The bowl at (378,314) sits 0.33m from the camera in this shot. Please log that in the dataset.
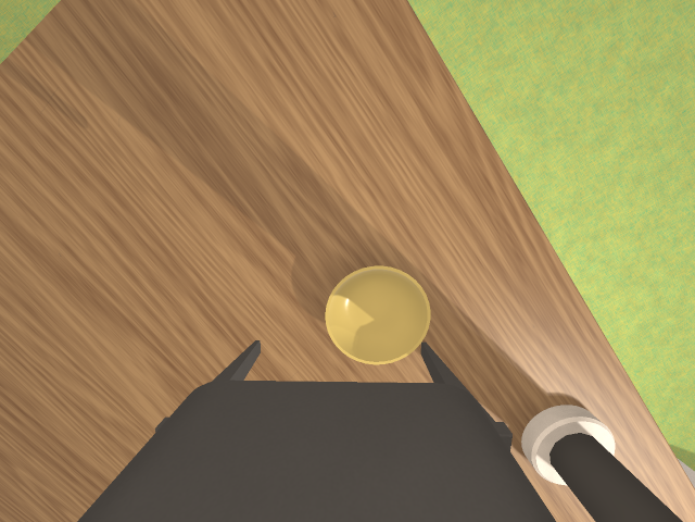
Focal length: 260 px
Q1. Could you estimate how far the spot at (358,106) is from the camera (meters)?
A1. About 0.287m.

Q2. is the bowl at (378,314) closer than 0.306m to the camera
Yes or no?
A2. No.

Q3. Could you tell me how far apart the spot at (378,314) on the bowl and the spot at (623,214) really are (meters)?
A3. About 1.693m.

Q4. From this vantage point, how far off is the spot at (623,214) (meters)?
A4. About 1.301m.

